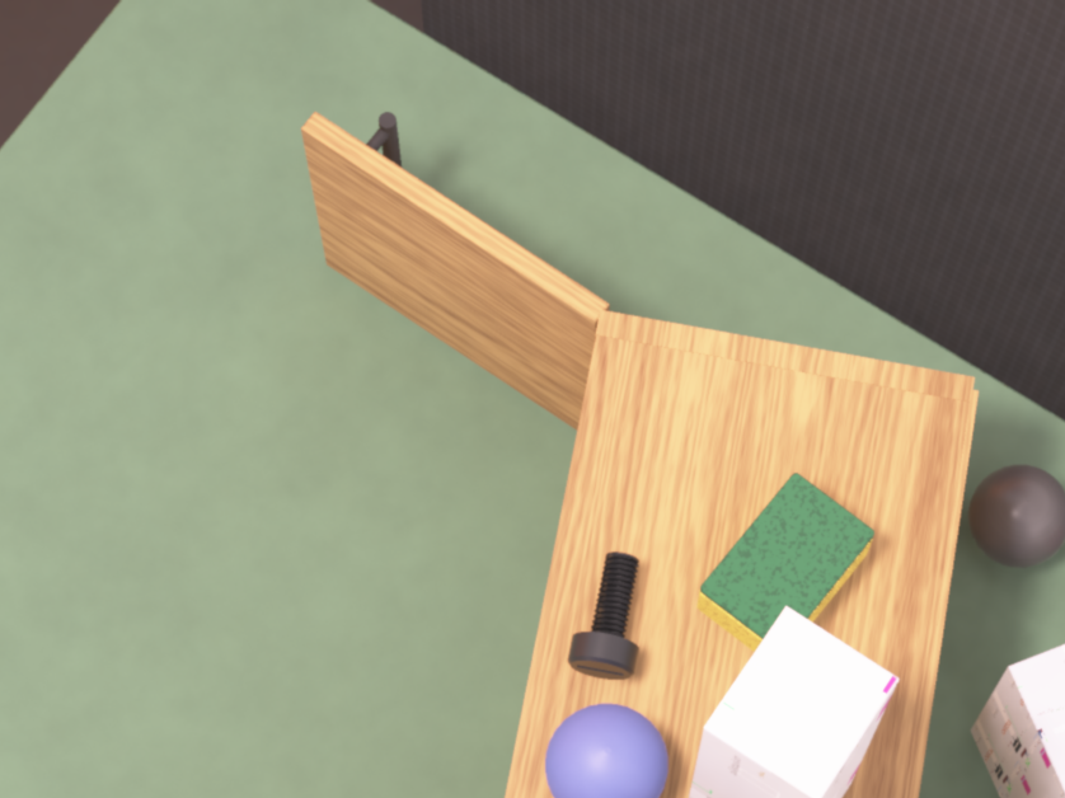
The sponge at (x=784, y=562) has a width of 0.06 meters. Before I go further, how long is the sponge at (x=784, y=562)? It's 0.09 meters long.
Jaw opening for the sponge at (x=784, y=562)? 0.06 meters wide.
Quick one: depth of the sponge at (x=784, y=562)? 1.54 meters.
